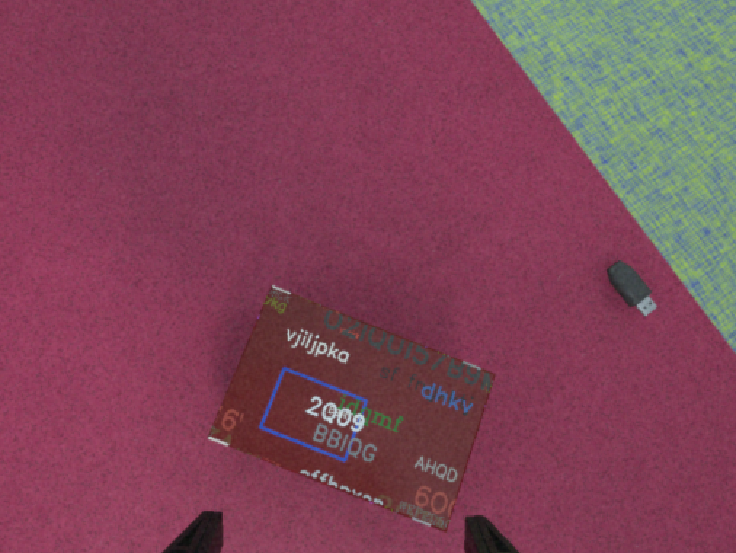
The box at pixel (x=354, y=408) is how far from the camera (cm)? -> ~22 cm.
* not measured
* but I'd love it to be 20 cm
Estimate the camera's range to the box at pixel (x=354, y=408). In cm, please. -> ~22 cm.
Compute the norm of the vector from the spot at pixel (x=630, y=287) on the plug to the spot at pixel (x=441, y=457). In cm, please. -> ~14 cm.
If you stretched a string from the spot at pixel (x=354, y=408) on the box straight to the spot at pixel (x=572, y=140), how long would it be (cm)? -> ~18 cm.
